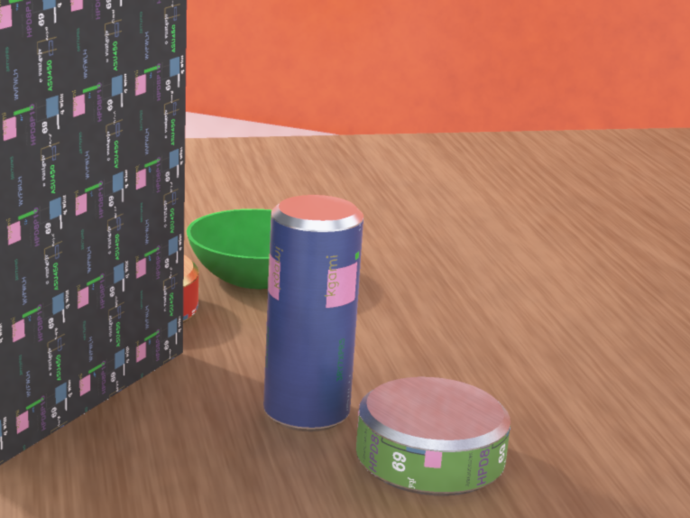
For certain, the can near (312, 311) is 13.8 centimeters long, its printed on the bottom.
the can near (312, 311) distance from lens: 75.7 centimeters.
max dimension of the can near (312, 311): 13.8 centimeters.
